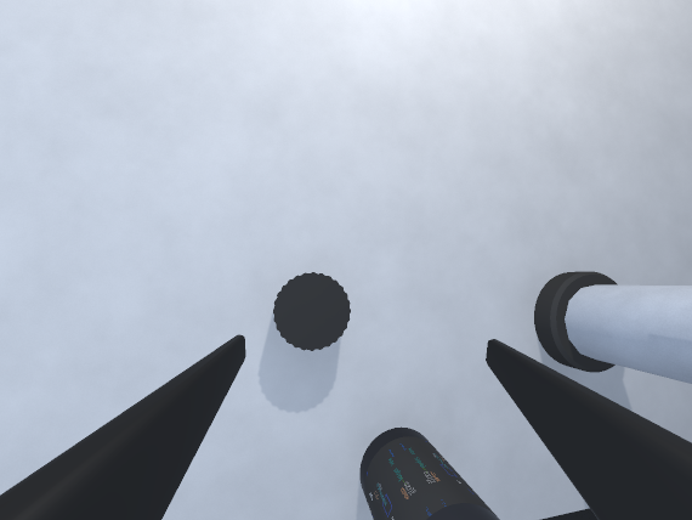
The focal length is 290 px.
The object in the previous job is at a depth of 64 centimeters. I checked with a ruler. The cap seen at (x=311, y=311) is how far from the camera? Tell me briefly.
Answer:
The distance between the lens and the cap seen at (x=311, y=311) is 21.1 centimeters.
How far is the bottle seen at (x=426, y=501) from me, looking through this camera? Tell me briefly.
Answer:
The bottle seen at (x=426, y=501) has a depth from the camera of 16.3 centimeters.
